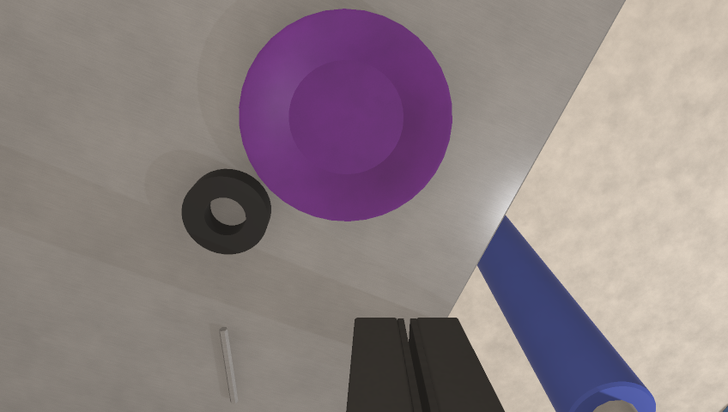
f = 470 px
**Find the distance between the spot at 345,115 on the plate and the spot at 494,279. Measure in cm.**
43

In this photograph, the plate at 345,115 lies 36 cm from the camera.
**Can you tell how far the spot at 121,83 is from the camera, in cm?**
34.8

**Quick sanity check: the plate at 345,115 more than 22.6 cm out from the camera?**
Yep.

